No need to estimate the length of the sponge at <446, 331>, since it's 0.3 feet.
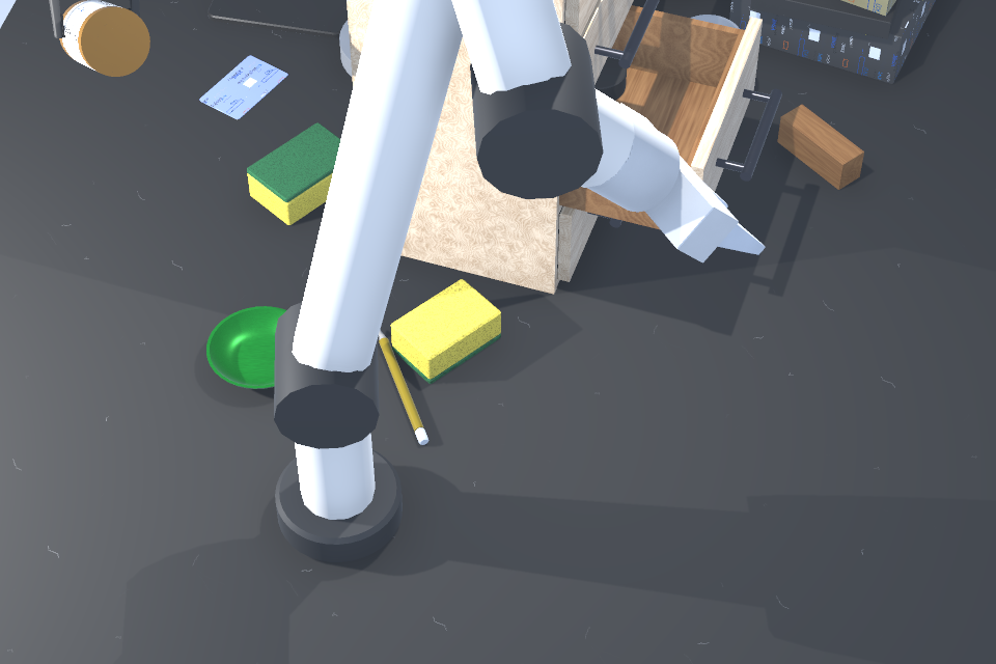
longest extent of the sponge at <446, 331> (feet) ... 0.3
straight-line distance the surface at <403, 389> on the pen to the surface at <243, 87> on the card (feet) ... 1.4
